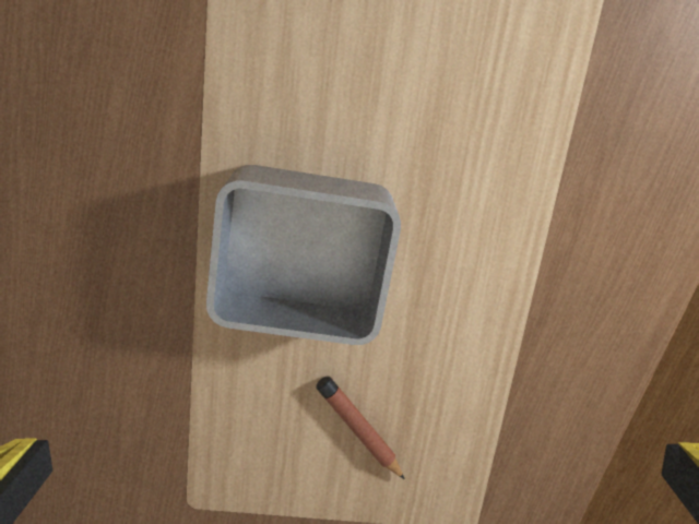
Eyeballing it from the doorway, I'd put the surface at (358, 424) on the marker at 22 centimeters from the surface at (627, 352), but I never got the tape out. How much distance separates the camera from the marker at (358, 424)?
Approx. 47.2 centimeters.

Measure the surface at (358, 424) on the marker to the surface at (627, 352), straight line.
Approx. 21.1 centimeters.

